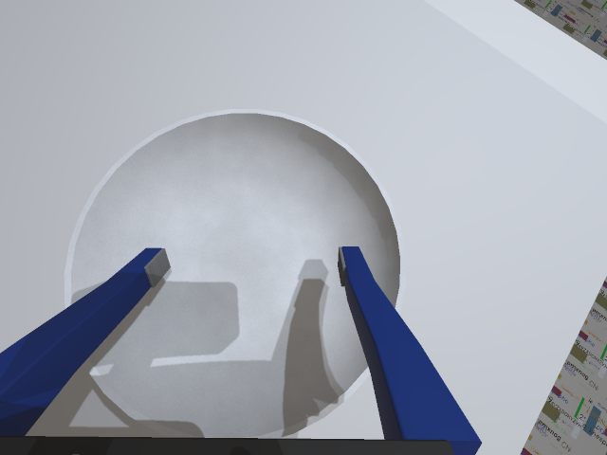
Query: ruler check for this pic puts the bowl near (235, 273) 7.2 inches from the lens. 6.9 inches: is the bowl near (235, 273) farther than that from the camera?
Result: yes
